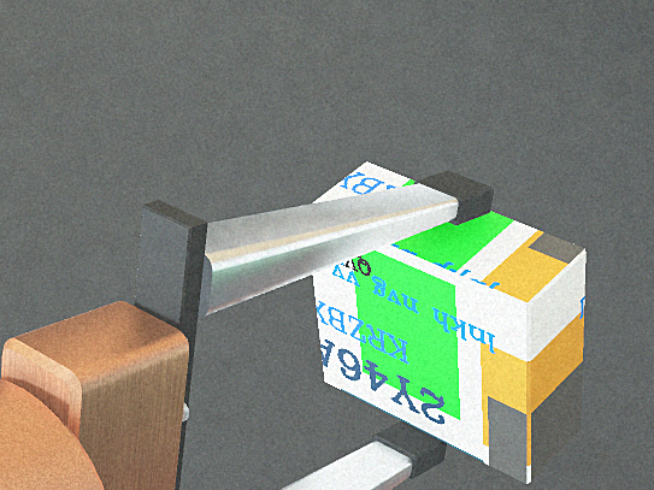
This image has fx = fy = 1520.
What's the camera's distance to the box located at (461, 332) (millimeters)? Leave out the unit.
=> 426
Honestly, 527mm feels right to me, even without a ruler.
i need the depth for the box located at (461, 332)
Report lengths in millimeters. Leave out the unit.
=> 426
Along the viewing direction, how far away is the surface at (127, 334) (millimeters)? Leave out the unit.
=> 333
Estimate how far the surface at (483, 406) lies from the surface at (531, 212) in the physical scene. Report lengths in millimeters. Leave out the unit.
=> 1199
